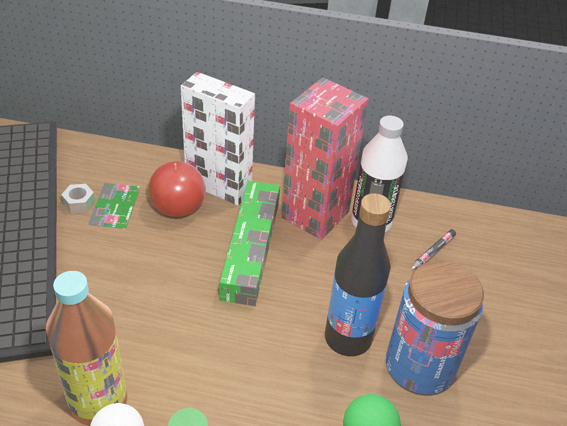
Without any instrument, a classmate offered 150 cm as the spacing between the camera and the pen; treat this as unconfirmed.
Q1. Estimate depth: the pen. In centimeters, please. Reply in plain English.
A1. The camera depth at the pen is 99.6 cm.

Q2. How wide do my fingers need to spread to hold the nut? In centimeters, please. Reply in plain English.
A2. Measured across, the nut comes to 4.3 cm.

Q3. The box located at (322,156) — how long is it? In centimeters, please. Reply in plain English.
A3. The longest visible dimension of the box located at (322,156) is 21.5 cm.

